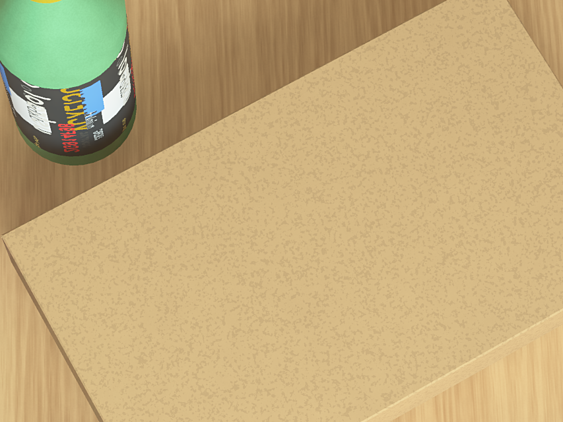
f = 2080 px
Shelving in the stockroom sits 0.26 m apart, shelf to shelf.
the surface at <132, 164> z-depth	0.98 m
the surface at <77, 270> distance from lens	0.92 m
